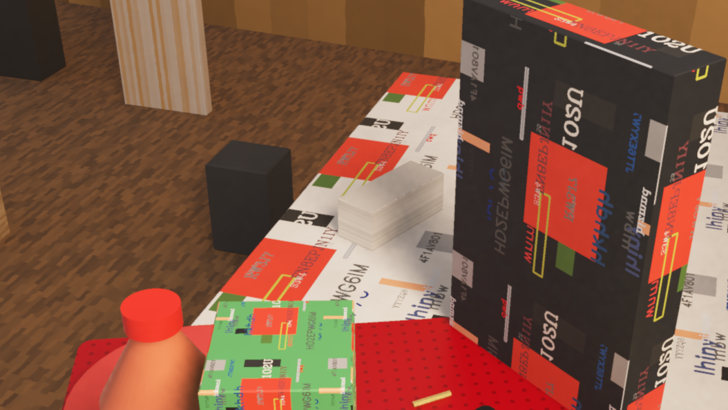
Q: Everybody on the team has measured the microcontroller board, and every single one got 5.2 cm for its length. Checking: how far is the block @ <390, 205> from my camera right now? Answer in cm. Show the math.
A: Physical span ~ 12.0 cm
Edges: (339, 233), (443, 177)
Span in the image = sqrt((443 - 339)**2 + (233 - 177)**2) = 118 px
Focal length ~ 990 px
Distance from the camera = focal length * physical span / span in the image = 990 * 12.0 / 118 = 100.7 cm
